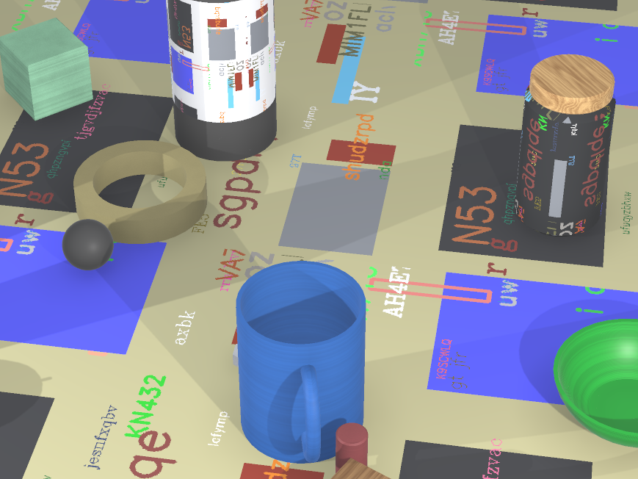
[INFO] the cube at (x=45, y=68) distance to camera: 144.1 centimetres
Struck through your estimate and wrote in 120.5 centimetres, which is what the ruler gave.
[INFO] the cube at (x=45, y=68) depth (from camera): 120.5 centimetres
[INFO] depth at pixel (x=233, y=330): 105.1 centimetres
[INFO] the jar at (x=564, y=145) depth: 106.8 centimetres
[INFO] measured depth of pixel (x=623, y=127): 121.8 centimetres
